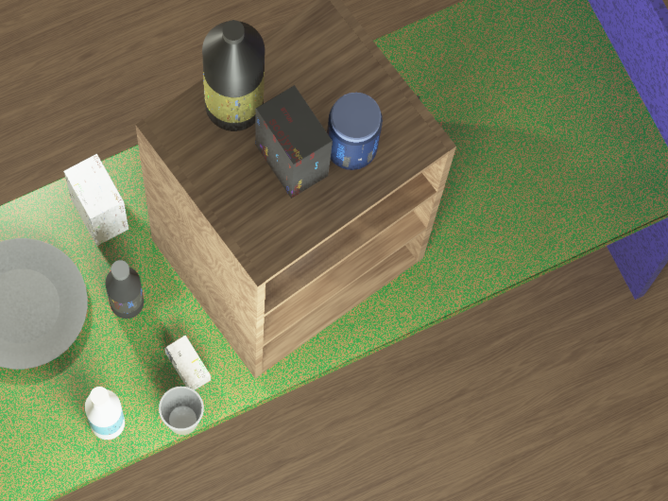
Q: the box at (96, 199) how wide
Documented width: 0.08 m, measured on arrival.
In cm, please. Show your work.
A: Physical span = 8.0 cm (given)
So the width is 8.0 cm.
